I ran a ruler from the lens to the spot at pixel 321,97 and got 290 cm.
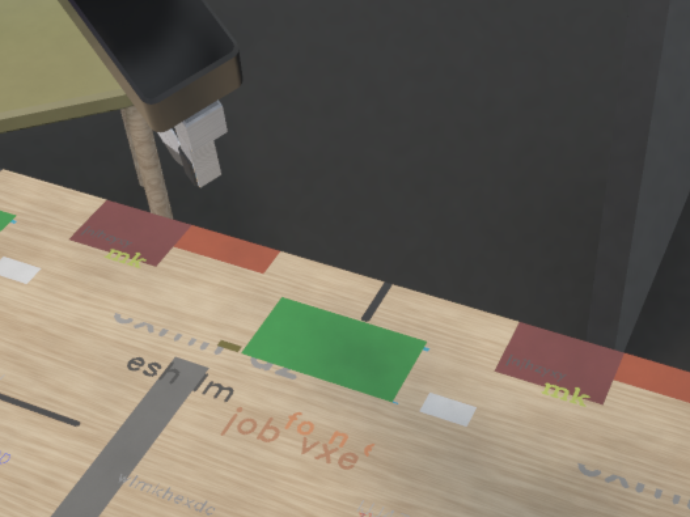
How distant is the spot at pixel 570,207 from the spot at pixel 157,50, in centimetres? Straight line: 206 cm.
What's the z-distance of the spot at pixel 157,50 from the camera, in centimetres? The depth is 57 cm.
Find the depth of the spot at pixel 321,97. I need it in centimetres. The camera is 290 cm from the spot at pixel 321,97.
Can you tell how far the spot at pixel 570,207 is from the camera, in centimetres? Depth: 254 cm.
